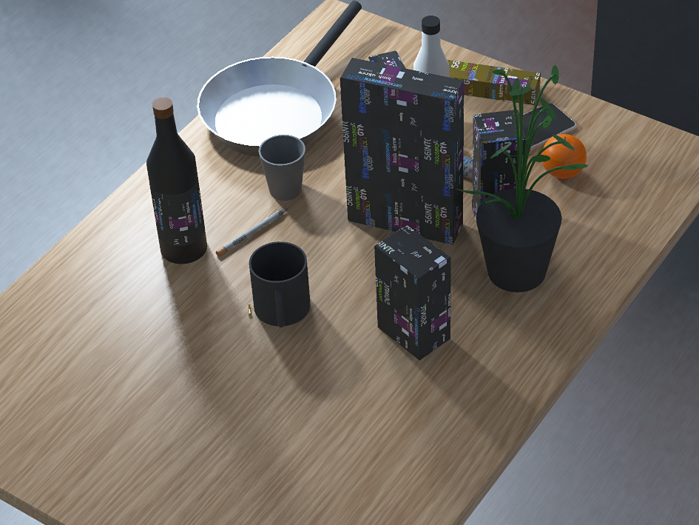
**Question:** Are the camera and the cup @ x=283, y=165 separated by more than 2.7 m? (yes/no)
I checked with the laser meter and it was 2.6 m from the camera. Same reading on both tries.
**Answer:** No

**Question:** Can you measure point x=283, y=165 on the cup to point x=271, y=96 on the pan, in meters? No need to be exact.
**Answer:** I get 0.3 m.

